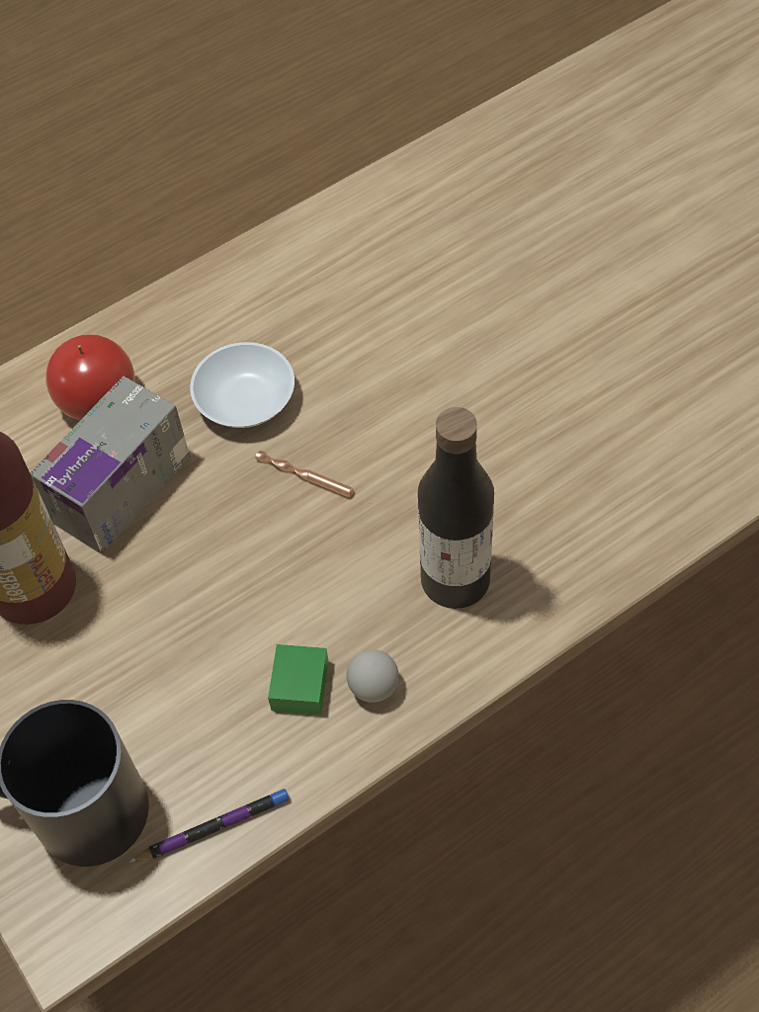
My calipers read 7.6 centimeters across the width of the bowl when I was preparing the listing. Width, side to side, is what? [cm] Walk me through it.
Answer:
True size ≈ 7.6 cm, as given
Answer: 7.6 cm
